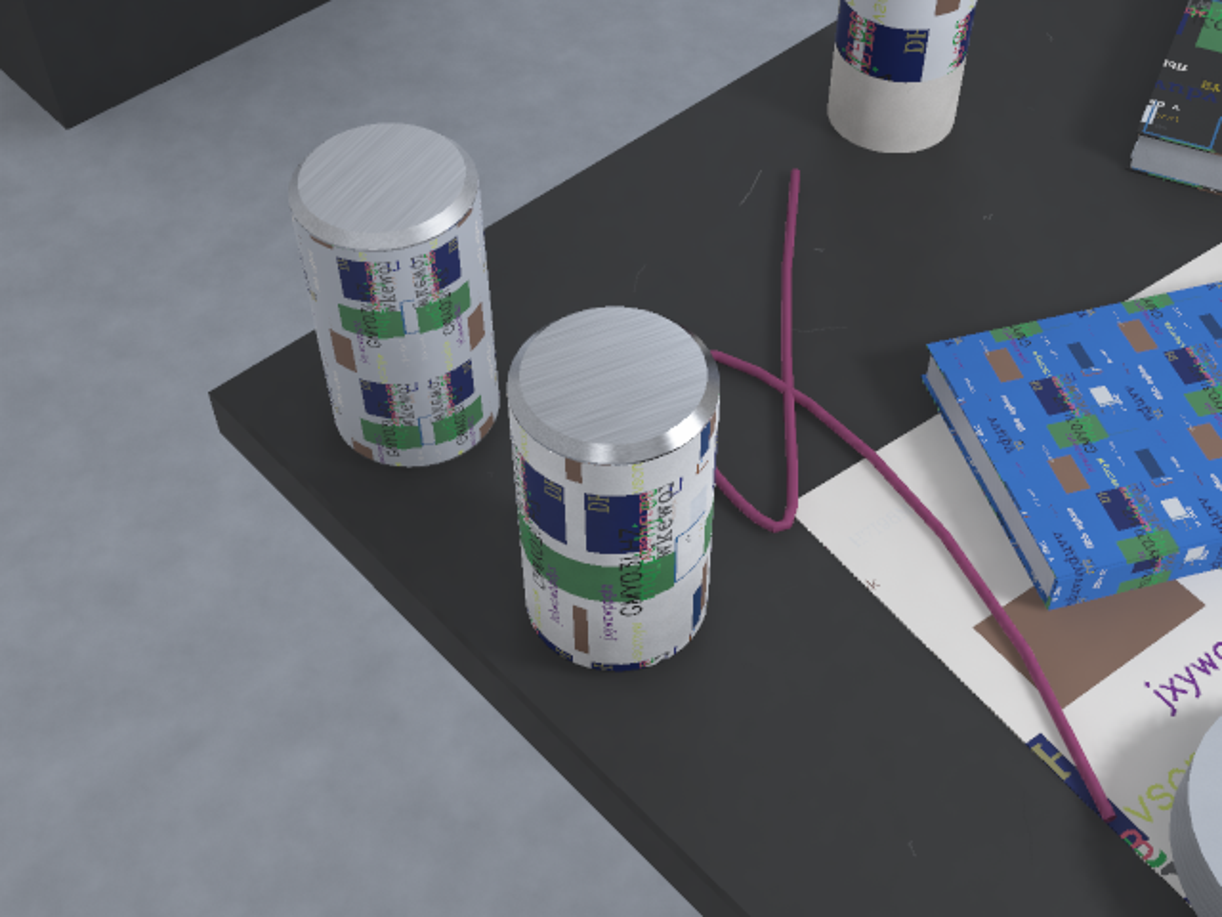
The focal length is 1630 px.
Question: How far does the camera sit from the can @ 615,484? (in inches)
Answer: 19.4 inches

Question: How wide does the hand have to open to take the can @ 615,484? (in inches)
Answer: 2.5 inches

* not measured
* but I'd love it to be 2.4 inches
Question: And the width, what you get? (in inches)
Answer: 2.5 inches

